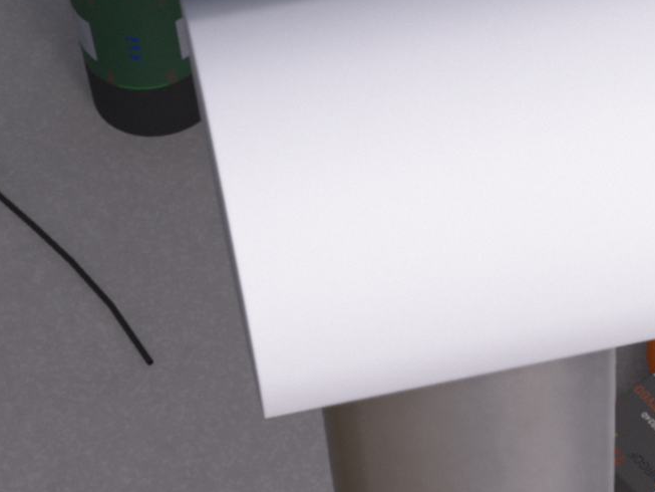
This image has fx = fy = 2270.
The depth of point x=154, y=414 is 117.8 cm.
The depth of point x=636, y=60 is 43 cm.
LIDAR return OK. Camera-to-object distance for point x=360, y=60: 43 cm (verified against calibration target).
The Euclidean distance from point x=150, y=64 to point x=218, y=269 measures 11.9 cm.
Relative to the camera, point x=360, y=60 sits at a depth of 43 cm.
